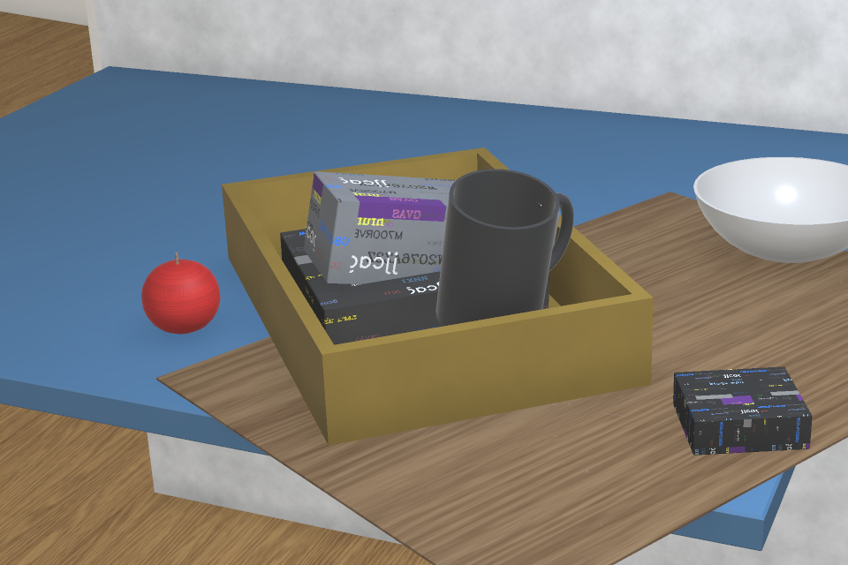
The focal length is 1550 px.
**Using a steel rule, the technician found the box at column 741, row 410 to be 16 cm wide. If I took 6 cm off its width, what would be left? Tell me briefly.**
It works out to 10 cm.

